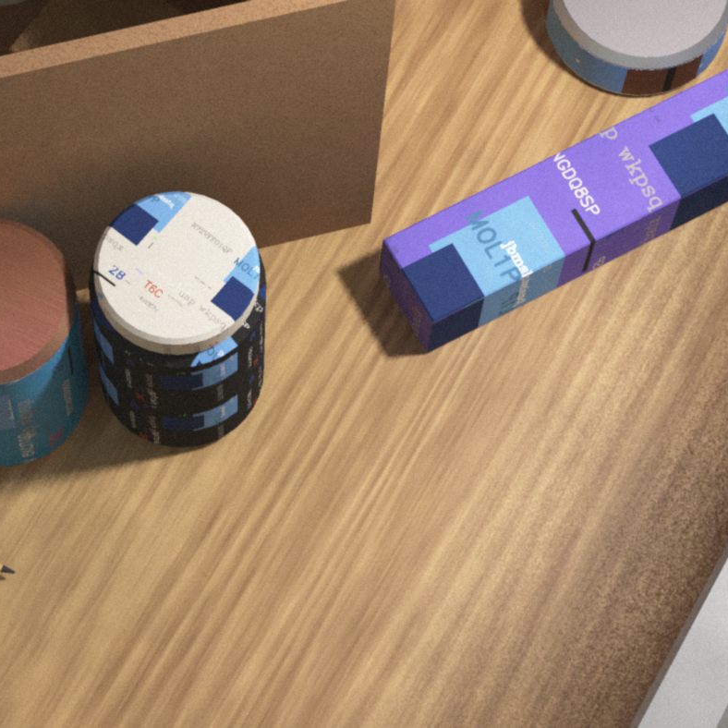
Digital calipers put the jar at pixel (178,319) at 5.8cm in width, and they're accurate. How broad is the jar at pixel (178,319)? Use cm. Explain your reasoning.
Physical size ≈ 5.8 cm (given)
There's nothing to calculate: the width is 5.8 cm.
